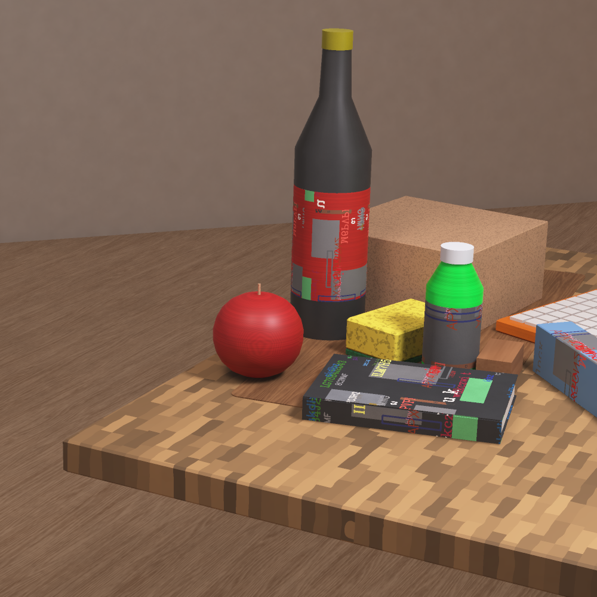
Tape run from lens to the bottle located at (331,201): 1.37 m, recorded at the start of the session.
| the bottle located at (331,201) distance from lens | 1.37 m |
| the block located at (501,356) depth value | 1.3 m |
